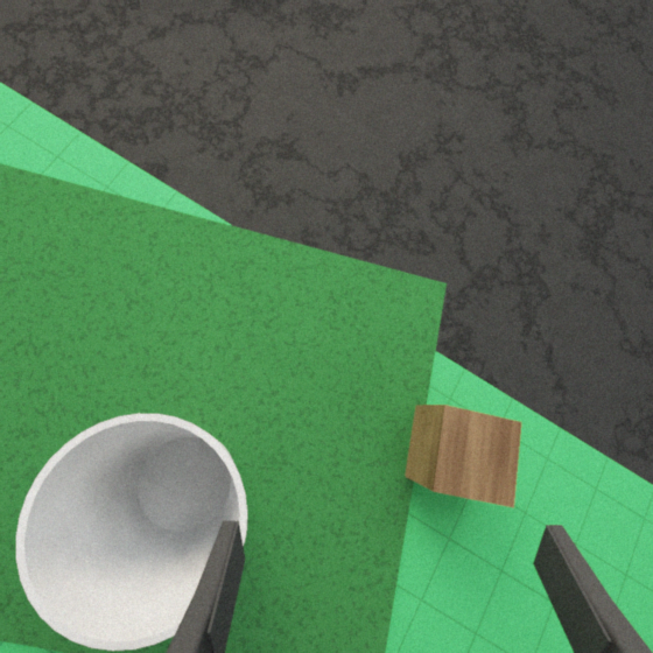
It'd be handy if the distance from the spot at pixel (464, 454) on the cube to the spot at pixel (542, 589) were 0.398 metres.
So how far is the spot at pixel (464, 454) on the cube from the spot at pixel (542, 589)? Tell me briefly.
0.131 metres or so.
